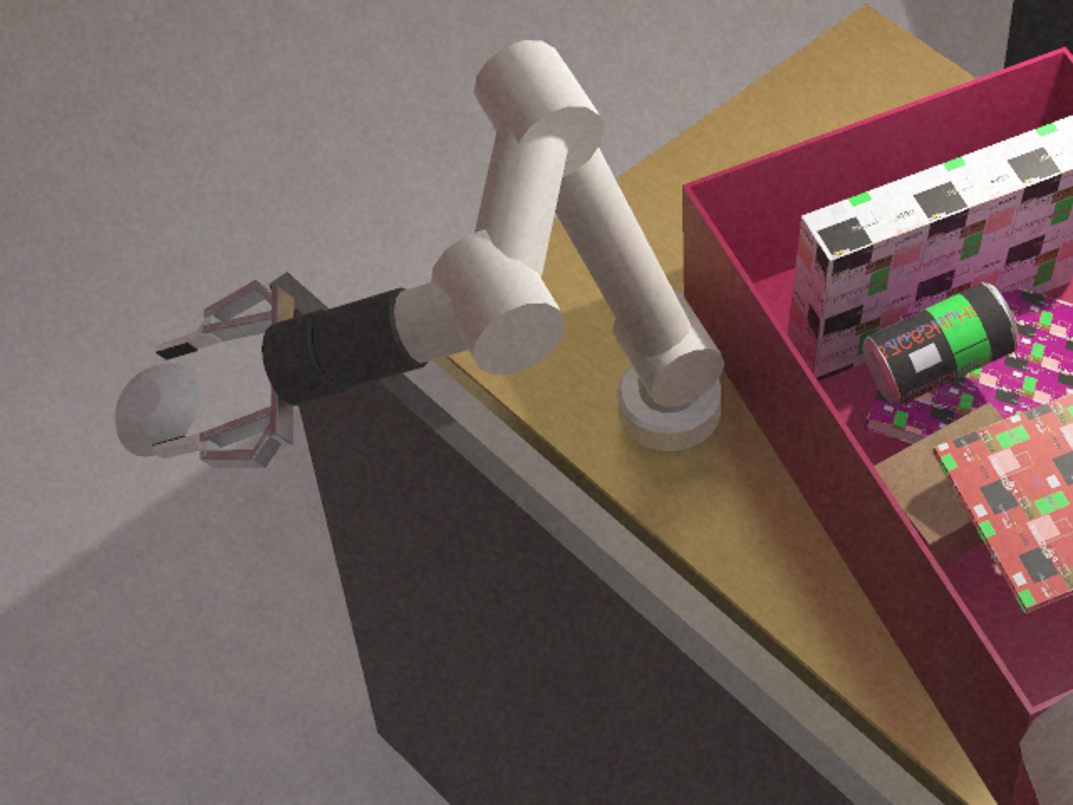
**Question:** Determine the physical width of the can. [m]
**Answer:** about 0.06 m

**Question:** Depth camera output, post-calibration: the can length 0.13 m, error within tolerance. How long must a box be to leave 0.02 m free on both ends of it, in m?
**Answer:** 0.17 m

